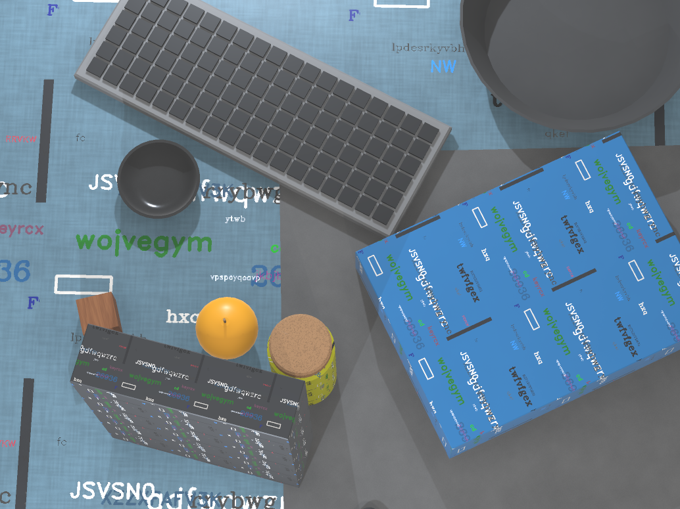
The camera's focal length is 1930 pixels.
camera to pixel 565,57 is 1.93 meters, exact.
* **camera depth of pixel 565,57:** 1.93 meters
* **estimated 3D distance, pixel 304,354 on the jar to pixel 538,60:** 0.43 meters
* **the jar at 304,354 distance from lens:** 1.71 meters
